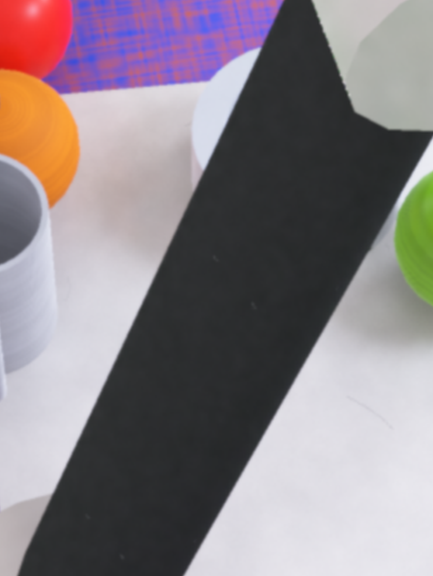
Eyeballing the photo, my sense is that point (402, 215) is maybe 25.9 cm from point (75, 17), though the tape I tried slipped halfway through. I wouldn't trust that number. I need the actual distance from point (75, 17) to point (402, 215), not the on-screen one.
23 cm

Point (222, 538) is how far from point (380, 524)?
7.4 cm

